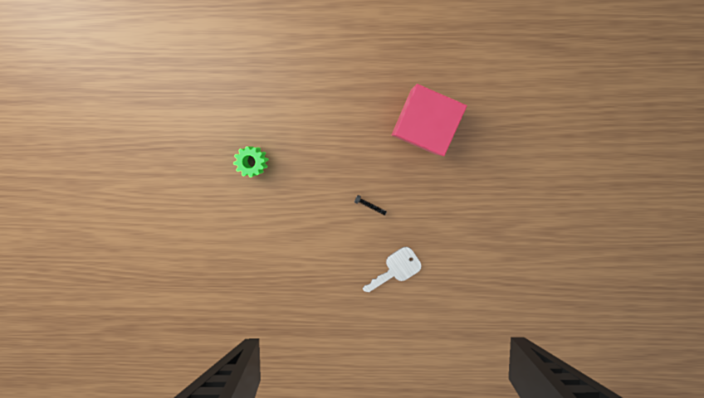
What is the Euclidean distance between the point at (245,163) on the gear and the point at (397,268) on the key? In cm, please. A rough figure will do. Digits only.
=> 16
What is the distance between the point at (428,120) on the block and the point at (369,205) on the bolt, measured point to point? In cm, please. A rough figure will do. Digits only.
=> 9
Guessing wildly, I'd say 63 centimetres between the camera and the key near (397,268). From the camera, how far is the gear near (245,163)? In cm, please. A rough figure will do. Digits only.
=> 37
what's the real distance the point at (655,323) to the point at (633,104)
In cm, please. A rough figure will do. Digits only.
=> 20
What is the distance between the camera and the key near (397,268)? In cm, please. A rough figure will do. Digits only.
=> 39
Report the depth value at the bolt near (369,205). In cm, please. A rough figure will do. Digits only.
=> 38
